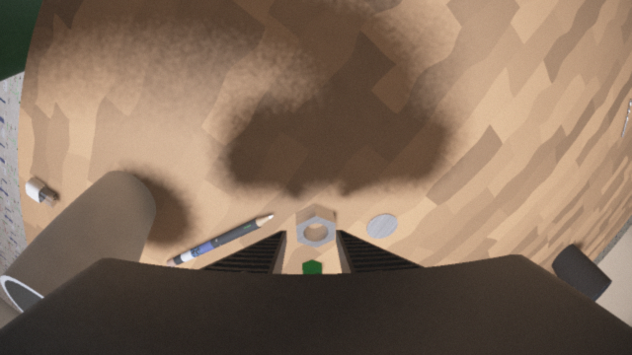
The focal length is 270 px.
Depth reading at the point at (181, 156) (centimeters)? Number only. 15.3
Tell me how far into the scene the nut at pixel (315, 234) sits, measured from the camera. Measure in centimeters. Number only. 18.7
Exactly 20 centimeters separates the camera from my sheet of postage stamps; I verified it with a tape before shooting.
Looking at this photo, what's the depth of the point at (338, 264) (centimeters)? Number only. 21.7
